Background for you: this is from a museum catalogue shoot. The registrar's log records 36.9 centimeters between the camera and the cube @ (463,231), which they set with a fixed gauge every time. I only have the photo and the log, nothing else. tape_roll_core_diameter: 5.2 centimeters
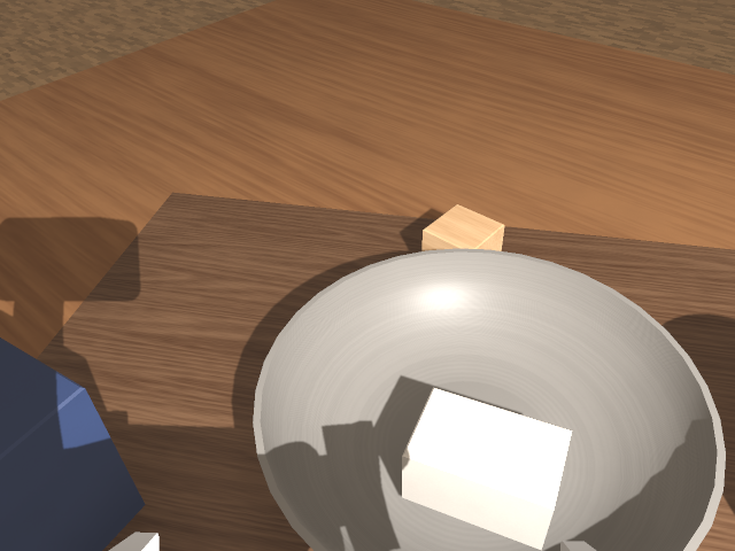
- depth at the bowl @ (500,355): 33.1 centimeters
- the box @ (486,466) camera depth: 24.5 centimeters
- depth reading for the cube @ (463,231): 36.9 centimeters
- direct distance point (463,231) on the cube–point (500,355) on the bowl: 7.9 centimeters
